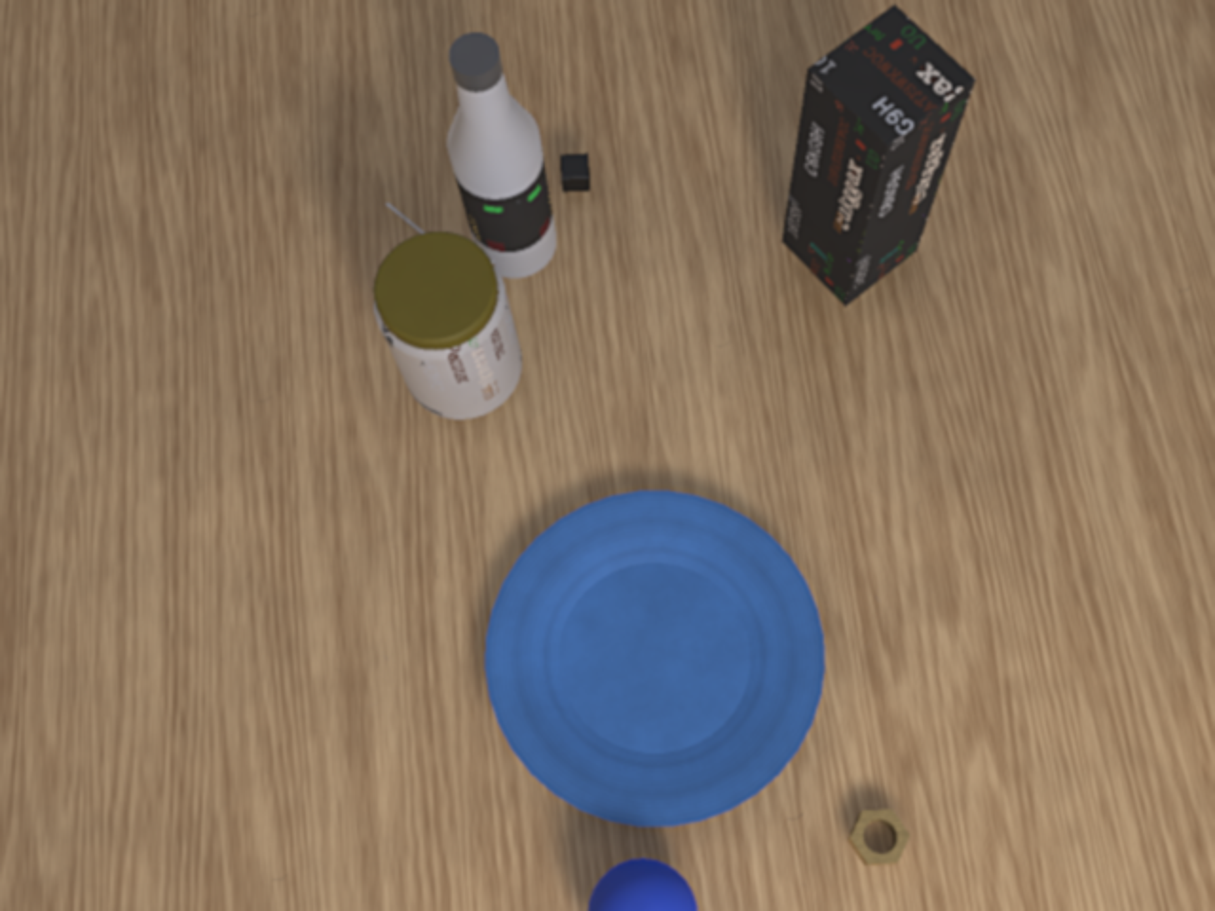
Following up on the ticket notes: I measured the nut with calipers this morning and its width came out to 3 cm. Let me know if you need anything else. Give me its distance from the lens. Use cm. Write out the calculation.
Actual span = 3.0 cm (as stated)
Edge pixels: (856, 852), (900, 823)
Apparent span = √((900 - 856)² + (852 - 823)²) = 53 px
Focal length ≈ 1420 px
Distance = focal length × actual span / apparent span = 1420 × 3.0 / 53 = 80.4 cm
